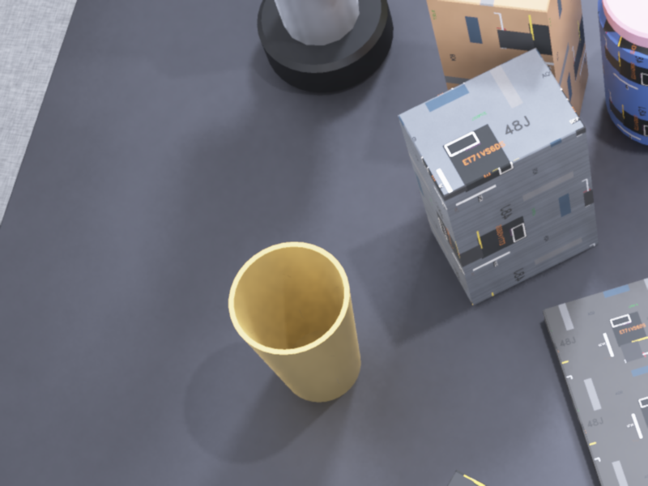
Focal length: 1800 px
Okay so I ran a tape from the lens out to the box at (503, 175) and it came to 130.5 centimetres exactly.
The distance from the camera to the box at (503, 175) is 130.5 centimetres.
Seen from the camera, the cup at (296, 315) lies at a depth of 144.9 centimetres.
